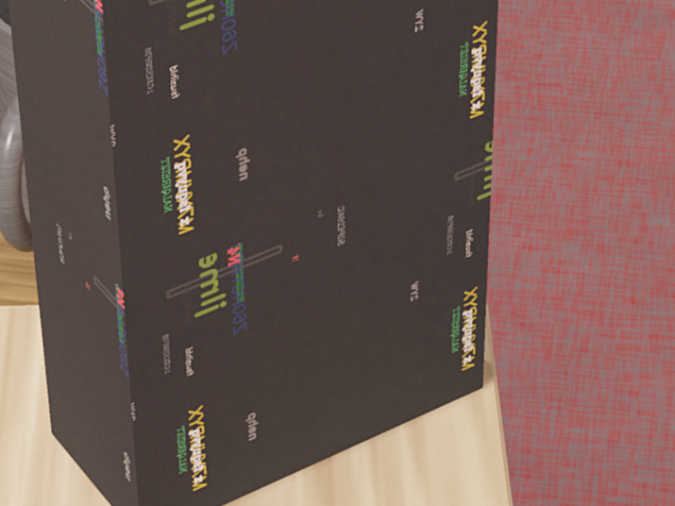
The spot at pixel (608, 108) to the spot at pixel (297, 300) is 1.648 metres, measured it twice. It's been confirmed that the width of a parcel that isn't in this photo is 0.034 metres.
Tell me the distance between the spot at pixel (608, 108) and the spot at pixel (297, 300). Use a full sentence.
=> The segment joining the spot at pixel (608, 108) and the spot at pixel (297, 300) has a length of 1.648 metres.
